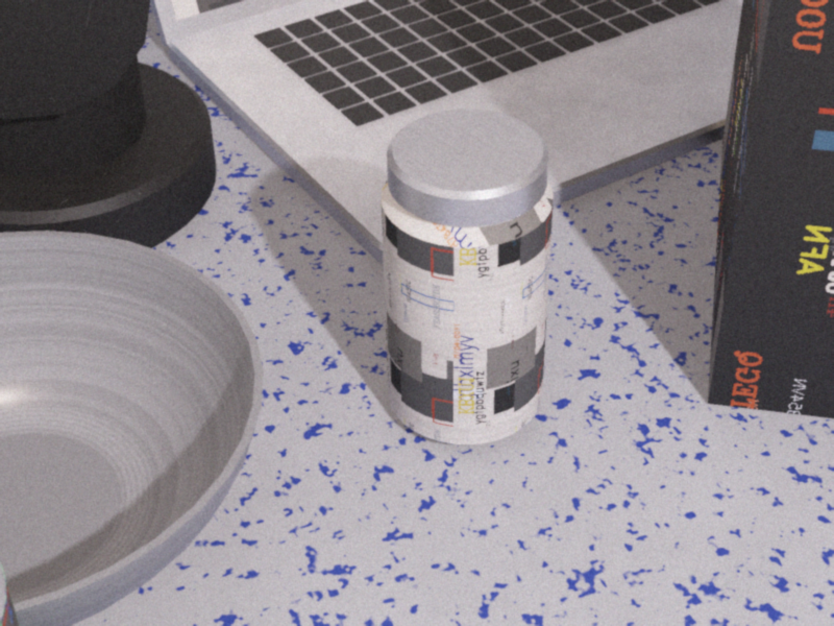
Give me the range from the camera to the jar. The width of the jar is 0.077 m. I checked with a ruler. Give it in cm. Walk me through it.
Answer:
True size ≈ 7.7 cm (as stated)
Edges: (384, 276), (548, 276)
Size in pixels = 548 - 384 = 164 px
Focal length ≈ 1430 px
Depth = focal length · true size / size in pixels = 1430 · 7.7 / 164 = 67.1 cm
